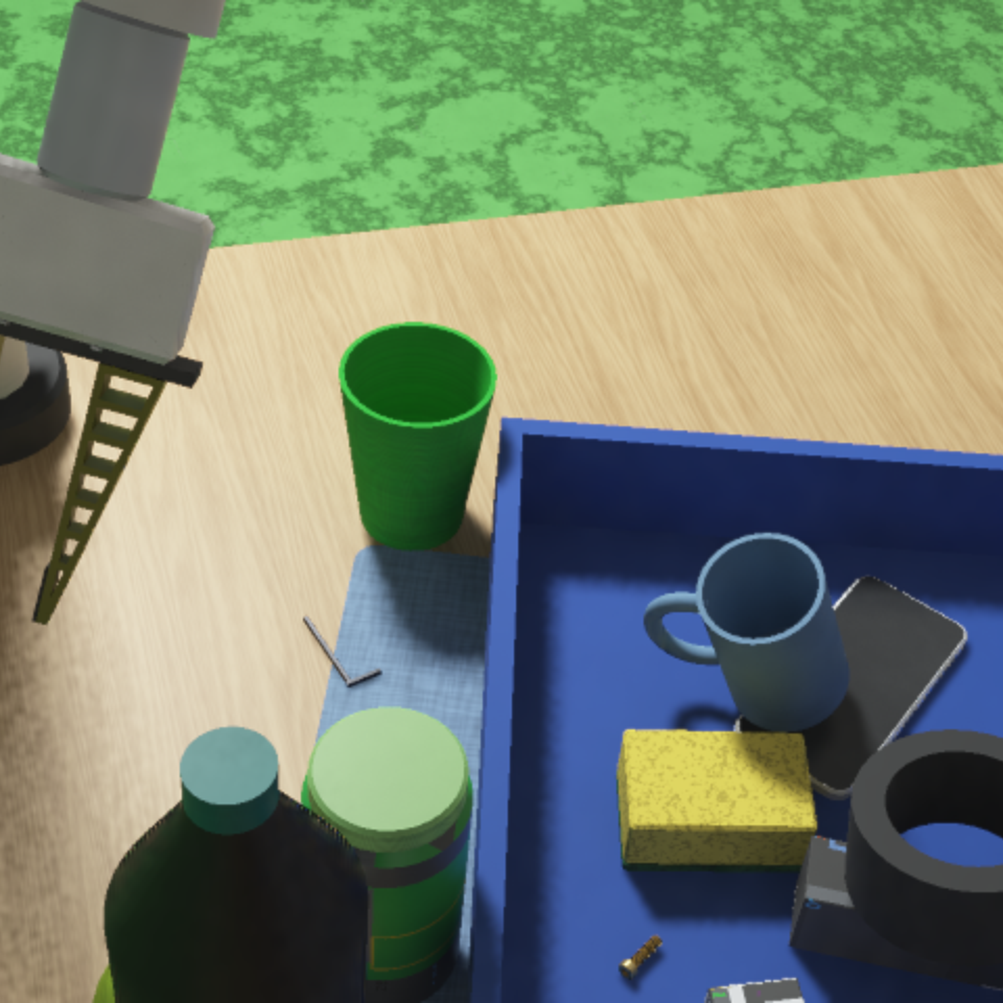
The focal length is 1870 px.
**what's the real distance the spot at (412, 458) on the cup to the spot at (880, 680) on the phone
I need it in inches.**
11

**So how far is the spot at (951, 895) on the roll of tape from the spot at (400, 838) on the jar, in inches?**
10

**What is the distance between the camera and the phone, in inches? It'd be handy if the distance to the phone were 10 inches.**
41

